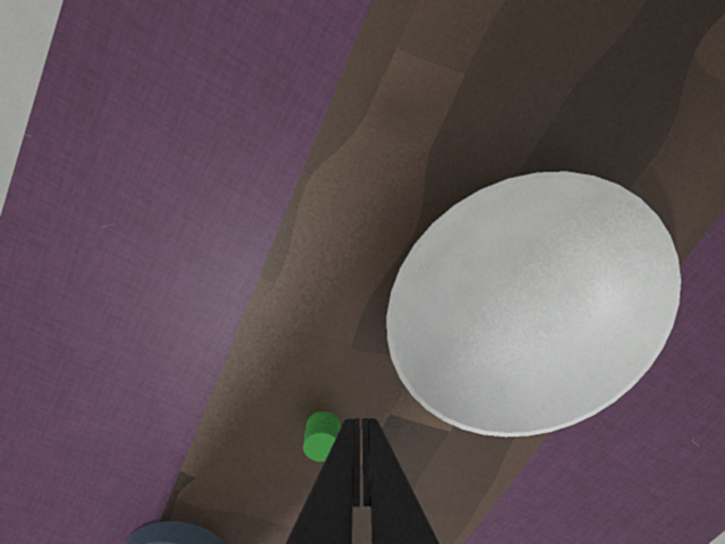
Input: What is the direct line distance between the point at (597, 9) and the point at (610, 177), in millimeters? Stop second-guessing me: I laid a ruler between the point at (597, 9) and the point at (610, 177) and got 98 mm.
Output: 98 mm
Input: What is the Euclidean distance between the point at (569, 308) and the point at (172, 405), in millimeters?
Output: 311 mm
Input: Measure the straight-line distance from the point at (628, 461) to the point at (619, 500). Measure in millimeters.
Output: 46 mm
